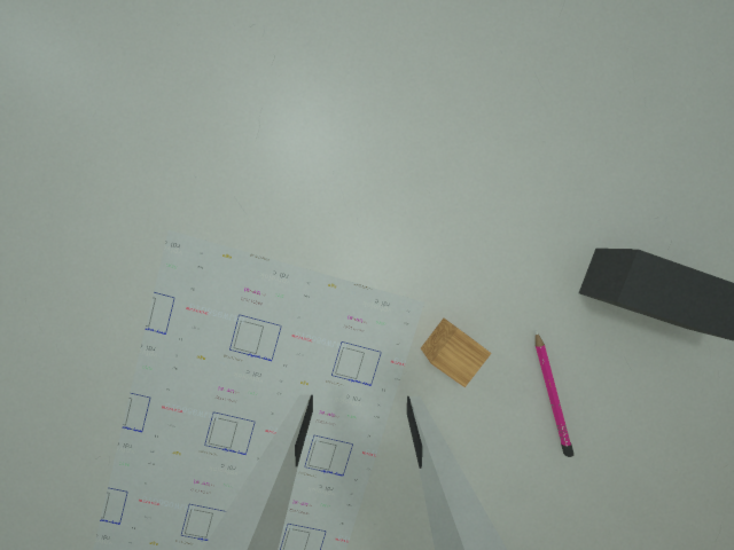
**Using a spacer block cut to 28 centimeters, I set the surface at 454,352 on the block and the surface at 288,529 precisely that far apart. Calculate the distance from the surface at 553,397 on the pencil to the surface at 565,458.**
around 8.8 centimeters

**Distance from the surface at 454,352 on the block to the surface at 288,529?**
28 centimeters

